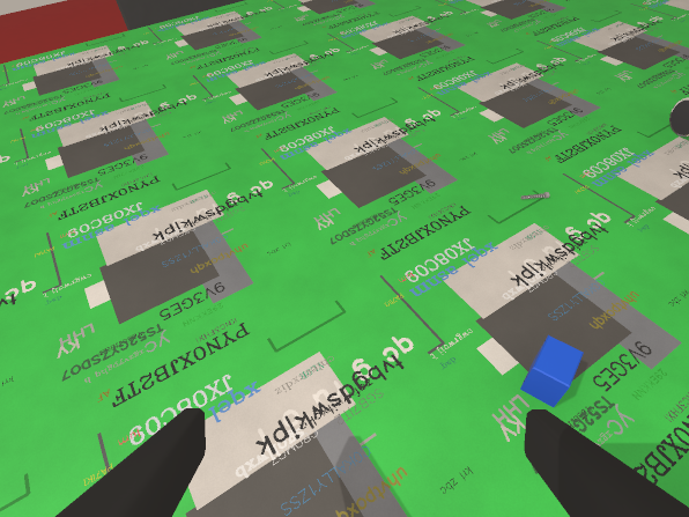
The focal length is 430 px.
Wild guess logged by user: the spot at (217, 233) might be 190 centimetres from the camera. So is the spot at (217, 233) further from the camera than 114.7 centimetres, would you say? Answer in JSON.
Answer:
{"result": false}
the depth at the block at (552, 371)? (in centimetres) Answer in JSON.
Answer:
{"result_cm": 21.4}
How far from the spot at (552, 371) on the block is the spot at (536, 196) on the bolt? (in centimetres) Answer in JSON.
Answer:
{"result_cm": 16.8}
